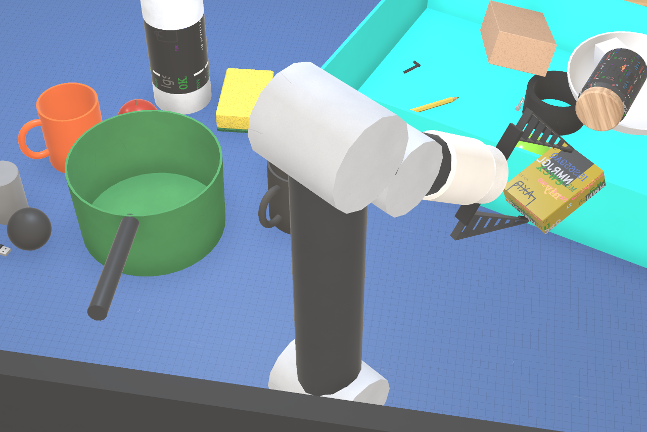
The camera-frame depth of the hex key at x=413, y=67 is 63.2 inches.
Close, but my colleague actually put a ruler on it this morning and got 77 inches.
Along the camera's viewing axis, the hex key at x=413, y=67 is 77 inches out.
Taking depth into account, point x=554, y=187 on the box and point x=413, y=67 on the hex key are 25.1 inches apart.
